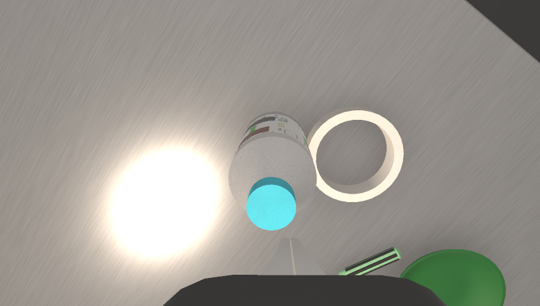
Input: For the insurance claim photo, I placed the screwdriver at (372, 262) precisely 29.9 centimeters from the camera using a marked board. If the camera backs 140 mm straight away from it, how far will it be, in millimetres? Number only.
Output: 439
